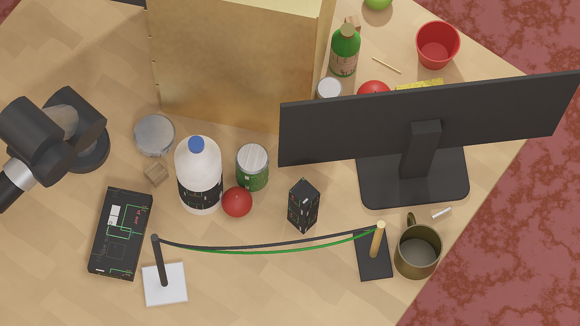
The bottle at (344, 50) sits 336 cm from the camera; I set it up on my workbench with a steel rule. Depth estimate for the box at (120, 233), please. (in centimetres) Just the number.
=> 333
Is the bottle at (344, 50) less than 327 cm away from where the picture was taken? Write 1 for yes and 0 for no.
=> 0
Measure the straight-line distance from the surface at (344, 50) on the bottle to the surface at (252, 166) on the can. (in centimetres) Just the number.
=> 32
